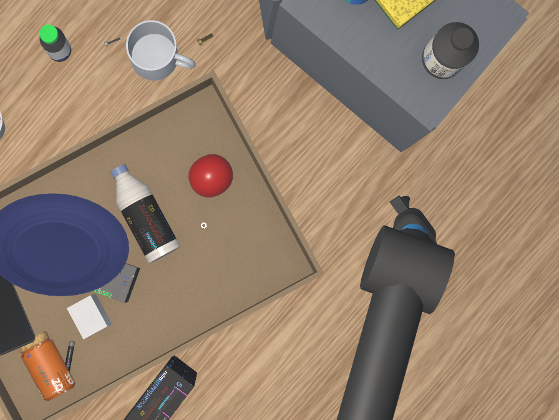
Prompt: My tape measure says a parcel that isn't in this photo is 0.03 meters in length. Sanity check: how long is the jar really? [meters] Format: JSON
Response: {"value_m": 0.1}

